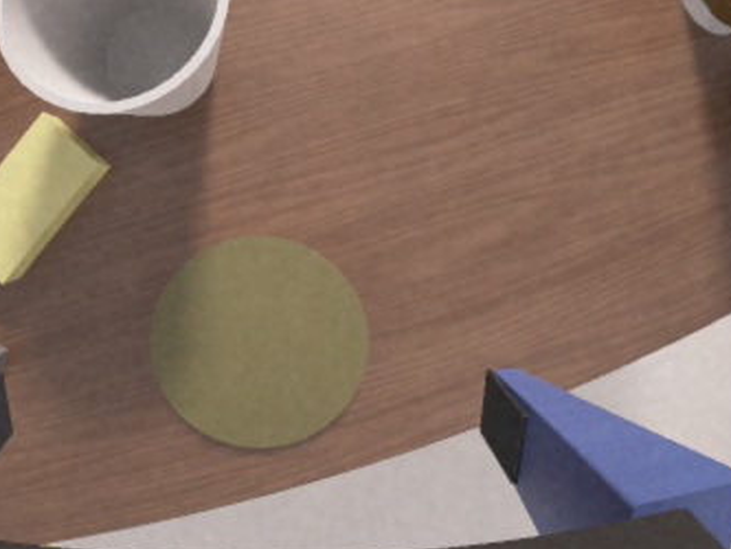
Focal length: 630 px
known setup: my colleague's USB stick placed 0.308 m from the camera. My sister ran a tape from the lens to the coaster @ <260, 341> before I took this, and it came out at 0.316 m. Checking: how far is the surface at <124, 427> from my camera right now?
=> 0.315 m
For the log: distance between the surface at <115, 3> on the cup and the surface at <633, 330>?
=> 0.337 m
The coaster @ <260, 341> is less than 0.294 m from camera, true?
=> No
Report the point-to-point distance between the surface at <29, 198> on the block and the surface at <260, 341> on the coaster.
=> 0.136 m
